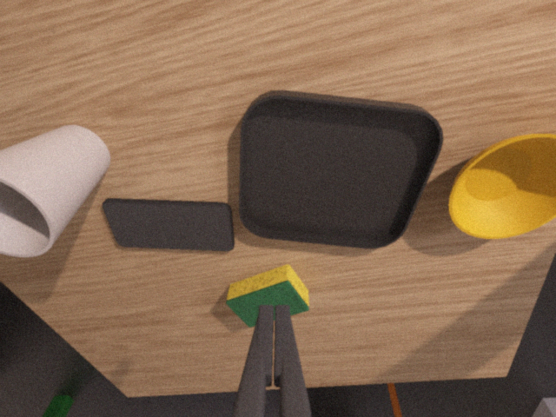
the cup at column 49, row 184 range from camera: 234 mm.
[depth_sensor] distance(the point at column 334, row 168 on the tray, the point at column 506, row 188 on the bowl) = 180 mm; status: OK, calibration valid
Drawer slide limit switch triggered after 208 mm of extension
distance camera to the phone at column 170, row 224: 363 mm.
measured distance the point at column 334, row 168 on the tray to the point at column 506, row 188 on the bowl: 180 mm.
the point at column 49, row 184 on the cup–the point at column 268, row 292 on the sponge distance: 254 mm.
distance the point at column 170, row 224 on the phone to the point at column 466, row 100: 328 mm.
